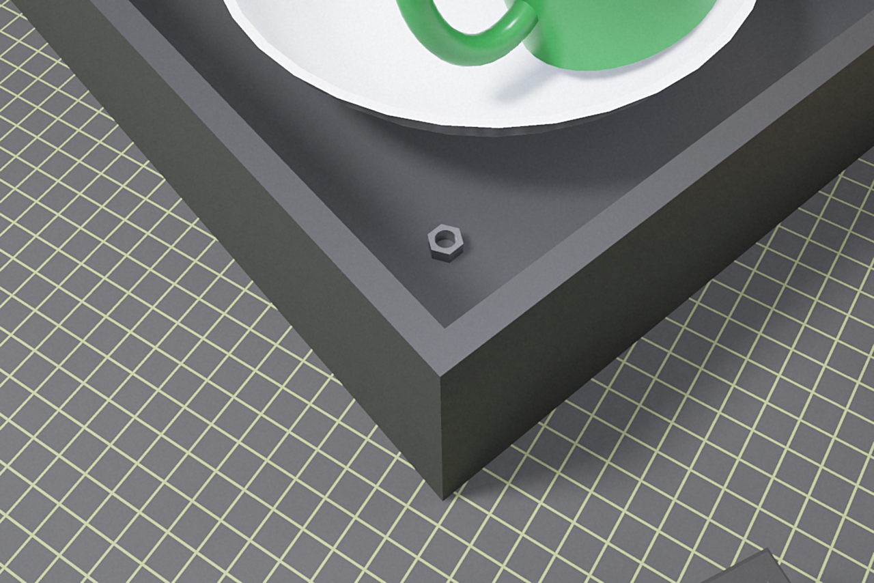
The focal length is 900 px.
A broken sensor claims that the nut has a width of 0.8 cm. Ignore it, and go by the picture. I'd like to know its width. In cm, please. 1
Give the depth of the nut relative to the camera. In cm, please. 26.9
